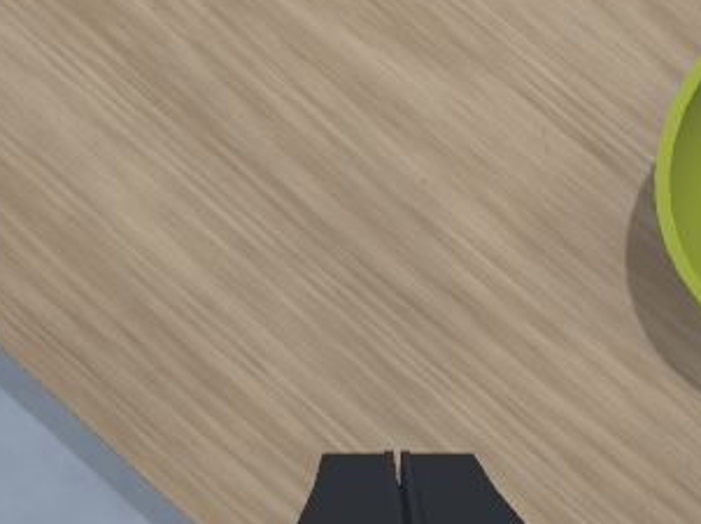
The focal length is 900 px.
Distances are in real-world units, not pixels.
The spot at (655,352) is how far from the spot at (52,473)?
About 54.5 centimeters
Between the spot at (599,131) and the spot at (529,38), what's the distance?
About 3 centimeters
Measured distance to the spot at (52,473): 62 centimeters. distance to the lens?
62 centimeters
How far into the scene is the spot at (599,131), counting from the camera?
About 21.5 centimeters
